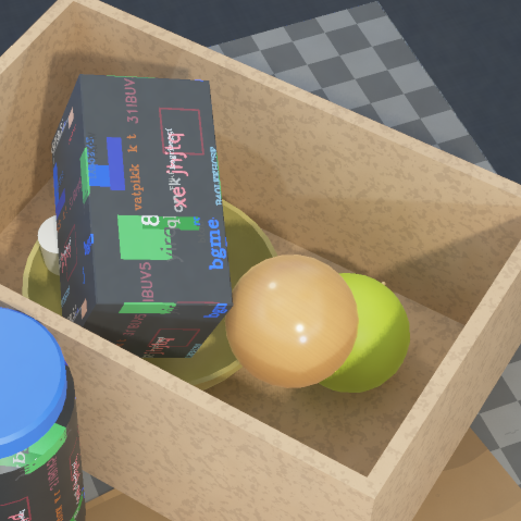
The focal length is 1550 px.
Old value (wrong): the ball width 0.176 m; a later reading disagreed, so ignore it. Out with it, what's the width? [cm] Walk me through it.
Distance from the camera ≈ 76.3 cm
Edge pixels: (244, 274), (339, 368)
Size in the image = √((339 − 244)² + (368 − 274)²) = 134 px
Actual size = distance from the camera × size in the image ÷ focal length = 76.3 × 134 ÷ 1550 = 6.6 cm
